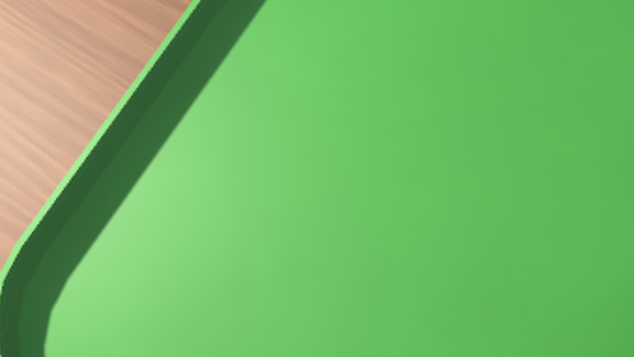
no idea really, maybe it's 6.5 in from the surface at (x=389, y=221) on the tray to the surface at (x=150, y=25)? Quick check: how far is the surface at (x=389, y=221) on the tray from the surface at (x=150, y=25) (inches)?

Roughly 5.7 in.

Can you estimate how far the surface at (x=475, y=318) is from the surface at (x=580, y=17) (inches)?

Roughly 5.3 in.

